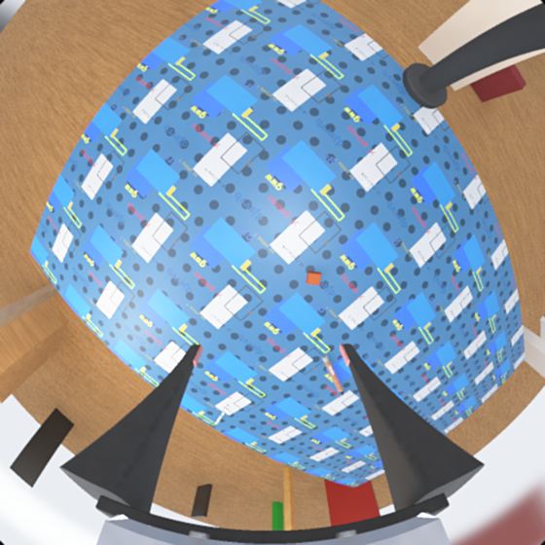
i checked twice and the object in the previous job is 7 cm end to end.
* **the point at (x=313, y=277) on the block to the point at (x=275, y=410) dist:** 31.6 cm
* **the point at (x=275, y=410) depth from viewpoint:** 46.2 cm
